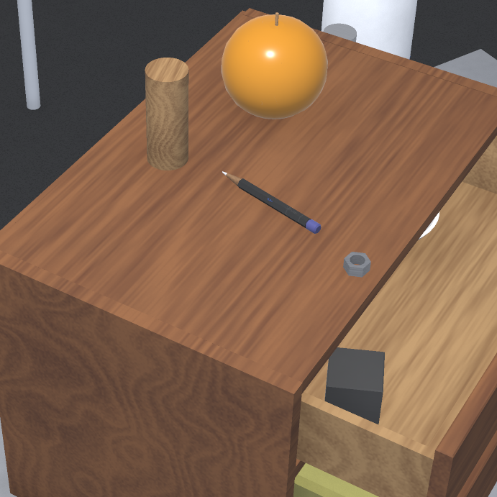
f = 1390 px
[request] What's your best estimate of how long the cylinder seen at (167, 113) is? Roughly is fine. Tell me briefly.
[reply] Around 9 cm long.
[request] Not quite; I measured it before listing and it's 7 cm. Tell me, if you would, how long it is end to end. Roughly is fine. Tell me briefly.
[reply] 7 cm end to end.
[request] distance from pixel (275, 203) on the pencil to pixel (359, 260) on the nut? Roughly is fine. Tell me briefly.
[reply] 7 cm
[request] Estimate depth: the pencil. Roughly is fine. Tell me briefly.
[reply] That's 82 cm.
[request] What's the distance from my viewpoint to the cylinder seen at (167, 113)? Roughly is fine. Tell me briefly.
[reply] That's 83 cm.
